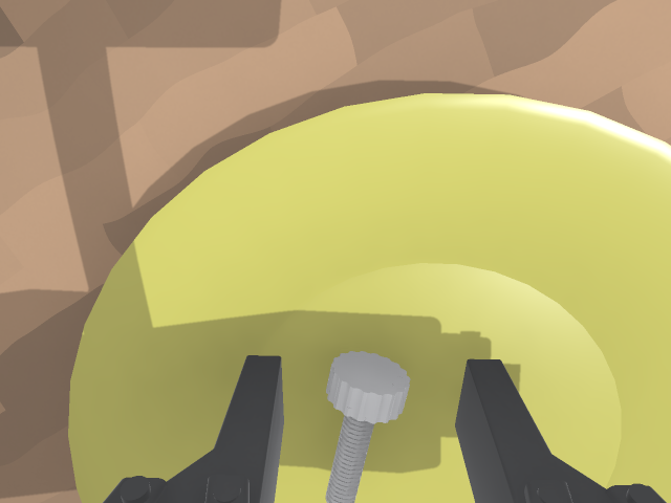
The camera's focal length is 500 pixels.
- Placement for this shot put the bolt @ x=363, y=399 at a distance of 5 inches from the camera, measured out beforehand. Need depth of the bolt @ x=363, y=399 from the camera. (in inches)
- 5 inches
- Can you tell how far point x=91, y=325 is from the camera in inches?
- 5.1 inches
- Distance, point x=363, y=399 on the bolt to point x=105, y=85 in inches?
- 4.3 inches
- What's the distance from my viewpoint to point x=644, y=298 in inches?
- 5.1 inches
